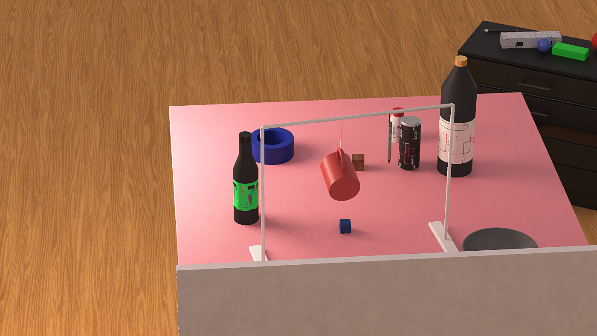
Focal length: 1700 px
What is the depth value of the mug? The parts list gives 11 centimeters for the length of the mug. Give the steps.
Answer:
Real size ≈ 11.0 cm (as stated)
Edges: (331, 153), (348, 199)
Size in pixels = √((348 − 331)² + (199 − 153)²) = 49 px
Distance from the camera = focal length × real size ÷ size in pixels = 1700 × 11.0 ÷ 49 = 381.6 cm
